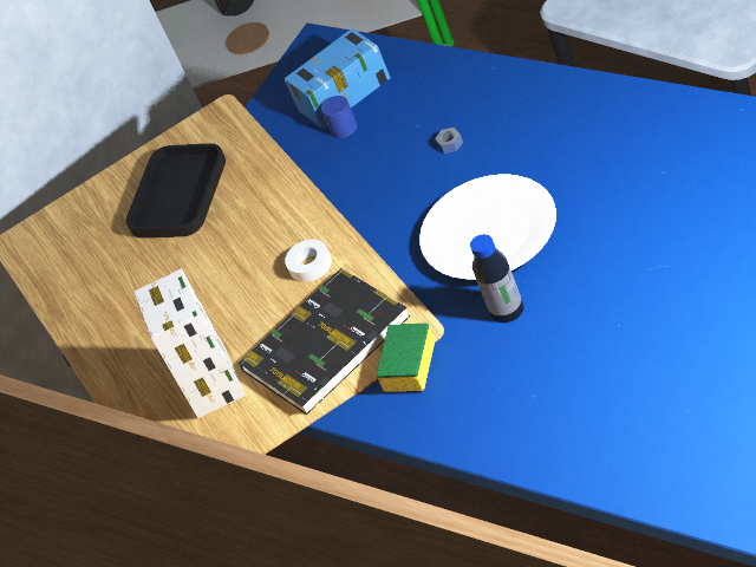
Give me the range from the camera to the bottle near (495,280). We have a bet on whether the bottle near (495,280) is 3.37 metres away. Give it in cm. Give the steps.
Real size ≈ 4.5 cm
Opposite edges: (478, 285), (511, 271)
Size in pixels = √((511 - 478)² + (285 - 271)²) = 36 px
Focal length ≈ 2080 px
Distance from the camera = focal length · real size / size in pixels = 2080 · 4.5 / 36 = 260.0 cm
